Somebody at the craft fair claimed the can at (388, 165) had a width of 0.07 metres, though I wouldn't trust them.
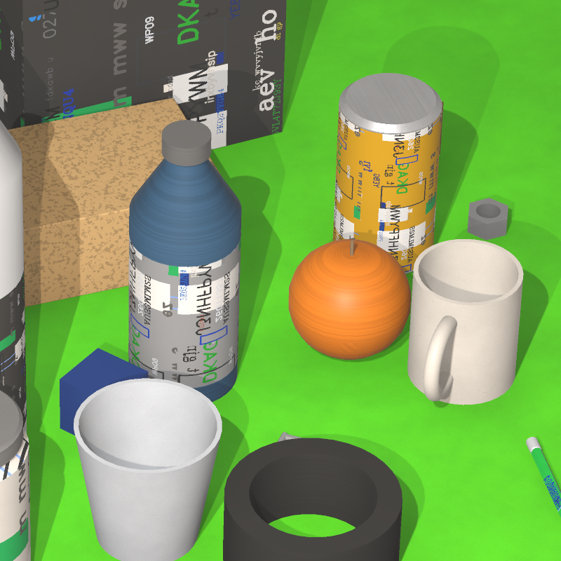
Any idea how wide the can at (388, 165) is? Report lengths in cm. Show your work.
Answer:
Depth ≈ 248.0 cm
Edges: (336, 169), (437, 175)
Size in pixels = √((437 − 336)² + (175 − 169)²) = 101 px
Focal length ≈ 3850 px
True size = depth × size in pixels / focal length = 248.0 × 101 / 3850 = 6.5 cm
